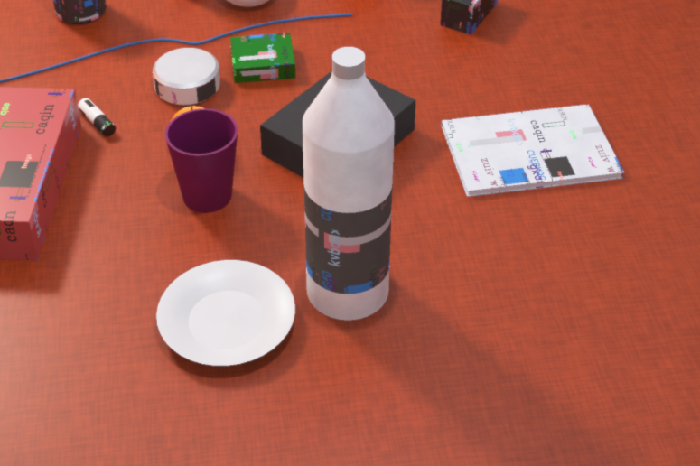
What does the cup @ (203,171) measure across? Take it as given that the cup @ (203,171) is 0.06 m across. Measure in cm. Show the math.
Physical size ≈ 6.0 cm, as given
There's nothing to calculate: the width is 6.0 cm.
